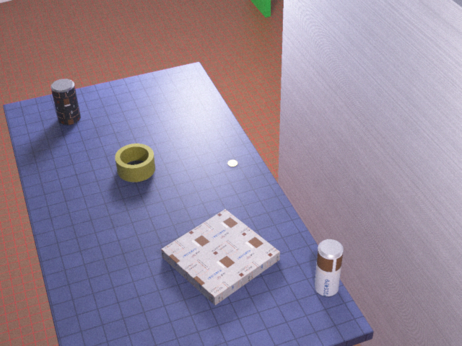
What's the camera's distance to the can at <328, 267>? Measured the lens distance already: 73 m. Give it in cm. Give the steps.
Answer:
73 m can't be right, so I'll go by the picture.
Actual size ~ 5.0 cm
Endpoints: (316, 266), (340, 268)
Apparent size = sqrt((340 - 316)**2 + (268 - 266)**2) = 24 px
Focal length ~ 710 px
Depth = focal length * actual size / apparent size = 710 * 5.0 / 24 = 147.9 cm
